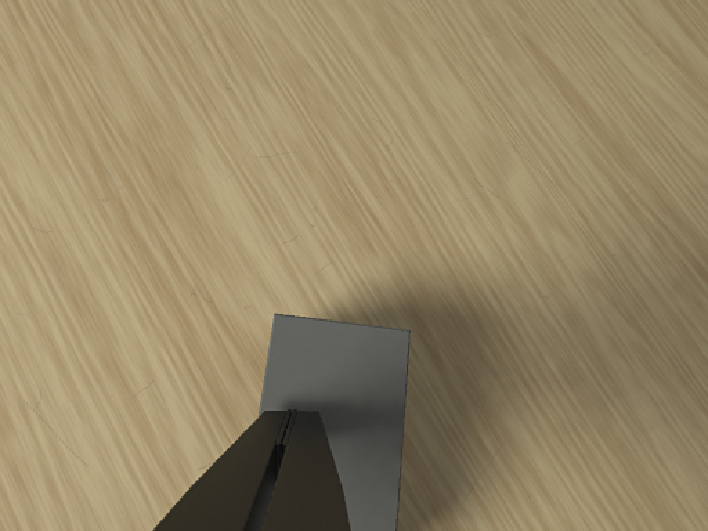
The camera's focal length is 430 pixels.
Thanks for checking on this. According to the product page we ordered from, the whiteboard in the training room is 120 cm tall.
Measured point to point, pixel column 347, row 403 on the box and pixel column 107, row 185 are 18.9 cm apart.
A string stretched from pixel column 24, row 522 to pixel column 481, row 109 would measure 34.5 cm.
